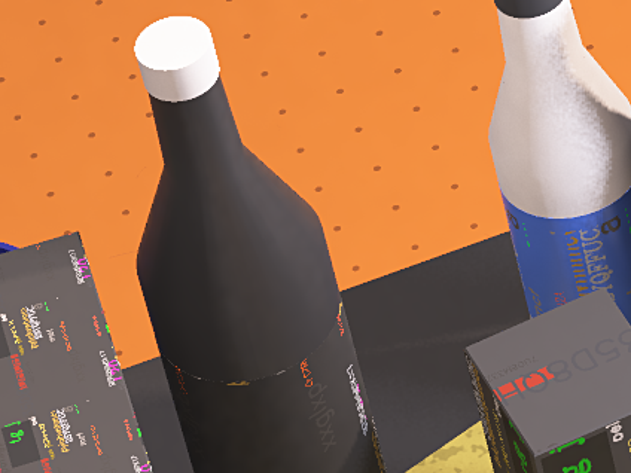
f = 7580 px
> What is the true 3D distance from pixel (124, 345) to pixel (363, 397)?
1.07 metres
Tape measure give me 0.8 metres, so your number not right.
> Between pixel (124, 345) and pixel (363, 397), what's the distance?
0.8 metres
